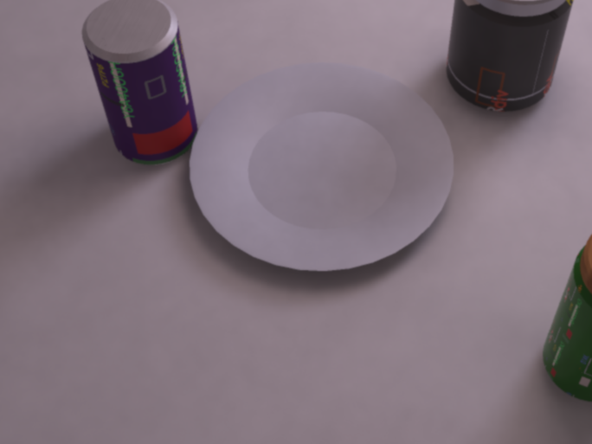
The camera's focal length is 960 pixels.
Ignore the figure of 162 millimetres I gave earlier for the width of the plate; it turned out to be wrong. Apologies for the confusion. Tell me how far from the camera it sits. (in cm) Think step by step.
Real size: about 20.0 cm
Edge pixels: (189, 166), (453, 166)
Size in the image = 453 - 189 = 264 px
Distance = focal length * real size / size in the image = 960 * 20.0 / 264 = 72.7 cm
